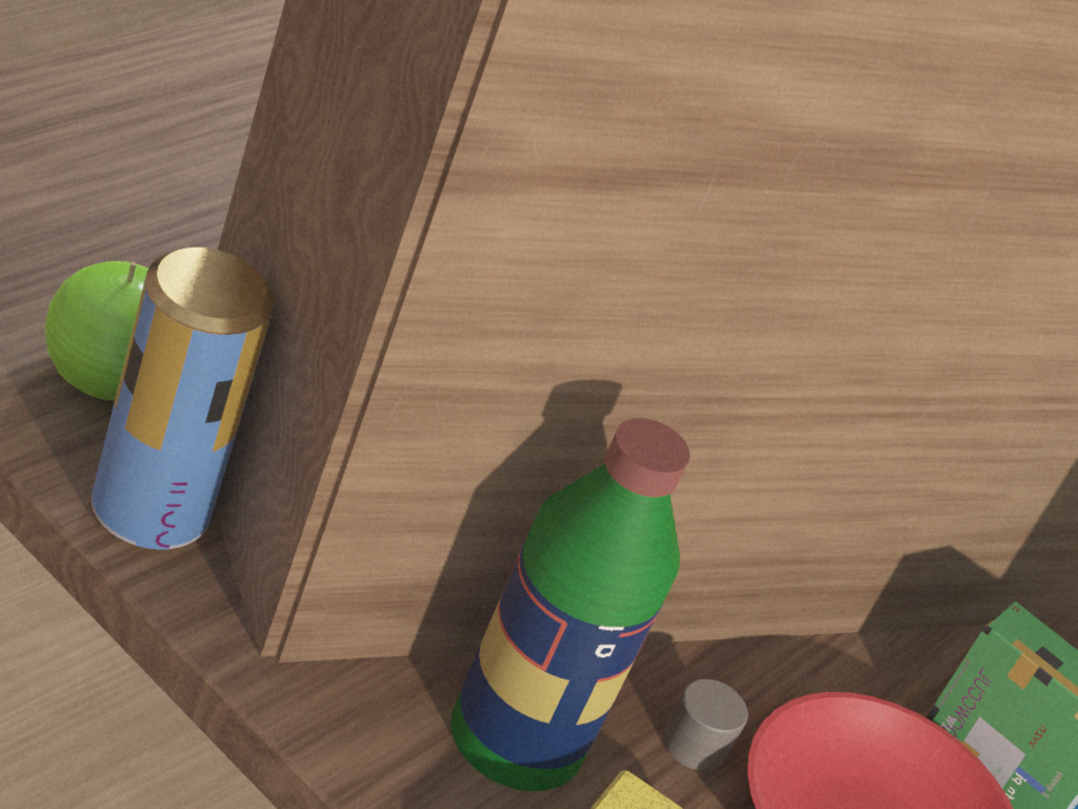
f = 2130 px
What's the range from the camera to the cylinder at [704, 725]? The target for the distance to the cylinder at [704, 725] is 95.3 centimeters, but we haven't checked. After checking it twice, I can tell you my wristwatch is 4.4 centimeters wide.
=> approx. 91.8 centimeters
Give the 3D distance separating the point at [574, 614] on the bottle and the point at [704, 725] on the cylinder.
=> approx. 11.9 centimeters
